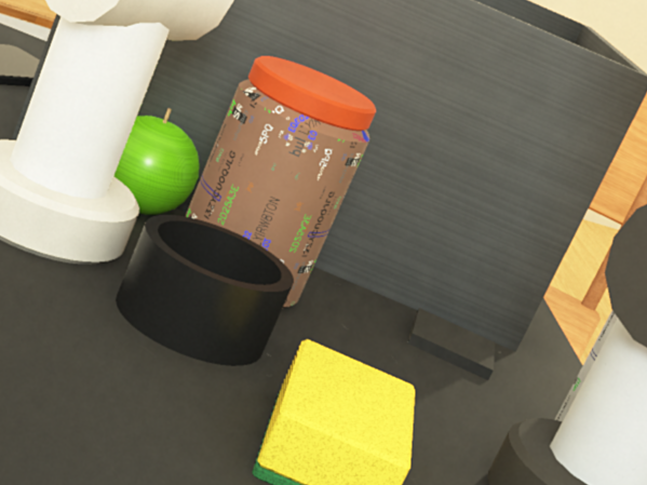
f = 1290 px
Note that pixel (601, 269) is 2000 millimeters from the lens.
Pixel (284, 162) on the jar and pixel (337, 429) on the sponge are 191 millimeters apart.
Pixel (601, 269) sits 2000 millimeters from the camera.
